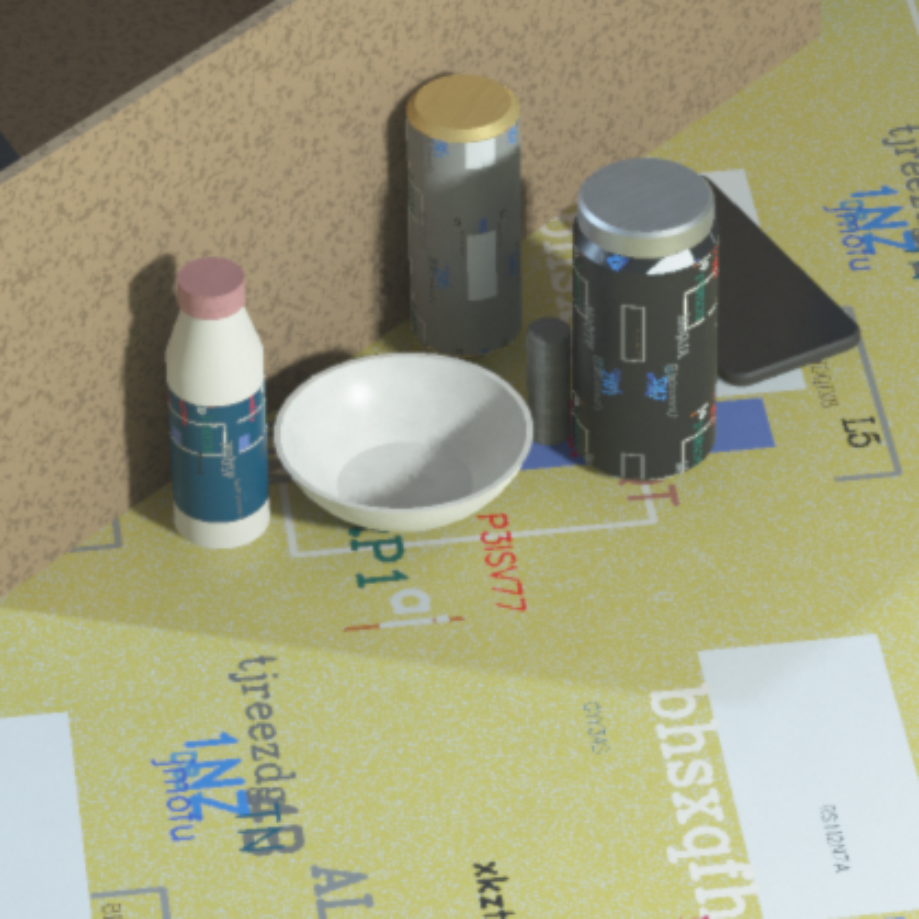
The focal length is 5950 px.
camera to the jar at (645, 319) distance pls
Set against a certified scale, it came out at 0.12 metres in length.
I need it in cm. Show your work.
Actual size = 12.0 cm (as stated)
Edge pixels: (645, 159), (645, 479)
Apparent size = 479 - 159 = 320 px
Depth = focal length * actual size / apparent size = 5950 * 12.0 / 320 = 223.1 cm
